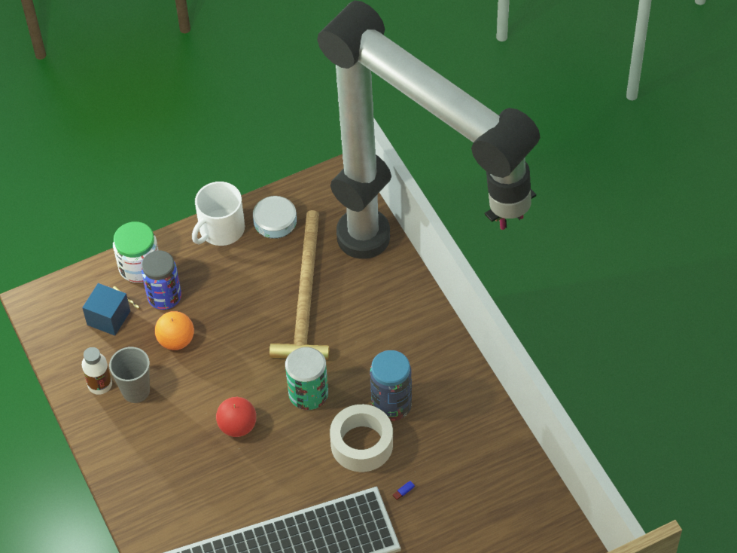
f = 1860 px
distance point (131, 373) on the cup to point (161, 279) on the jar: 0.2 m
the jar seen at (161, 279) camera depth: 3.5 m
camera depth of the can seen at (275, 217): 3.7 m
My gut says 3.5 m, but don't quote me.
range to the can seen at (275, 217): 3.7 m
